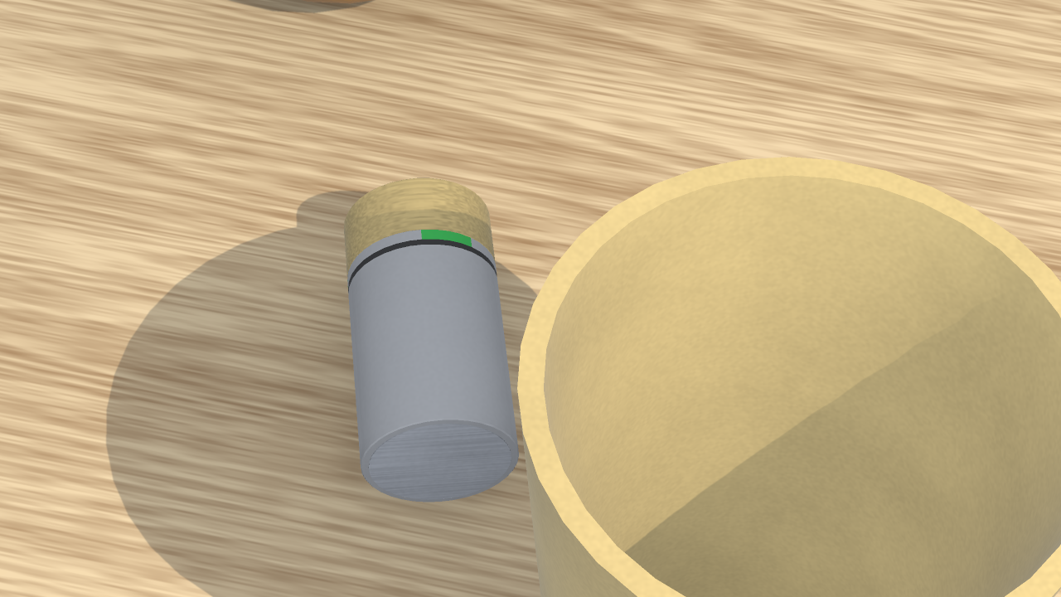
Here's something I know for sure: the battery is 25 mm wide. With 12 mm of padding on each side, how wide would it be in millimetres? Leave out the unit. 49
